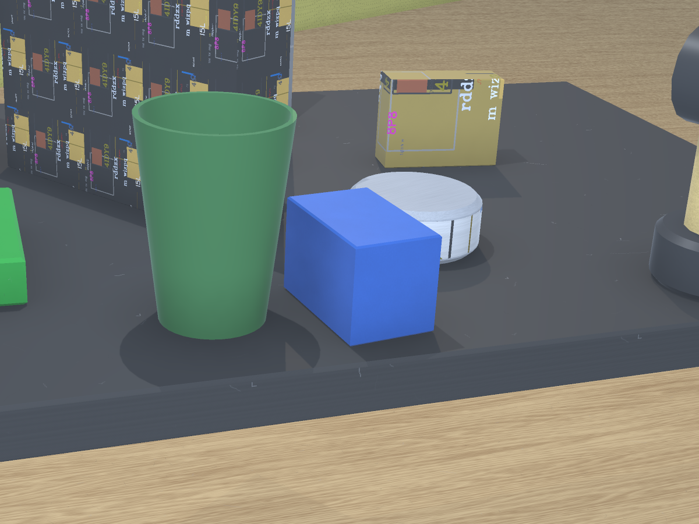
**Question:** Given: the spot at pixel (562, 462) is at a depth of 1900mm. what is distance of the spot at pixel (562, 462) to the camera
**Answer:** The spot at pixel (562, 462) sits 1900mm from the camera.

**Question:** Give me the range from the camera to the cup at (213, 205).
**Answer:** The distance from the camera to the cup at (213, 205) is 588mm.

